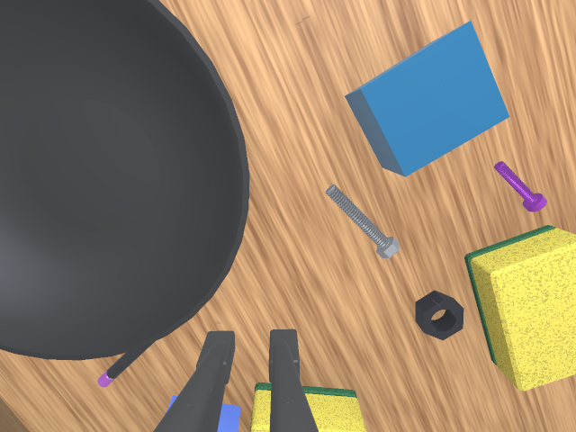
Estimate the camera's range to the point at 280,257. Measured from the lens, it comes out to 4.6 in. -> 4.6 in
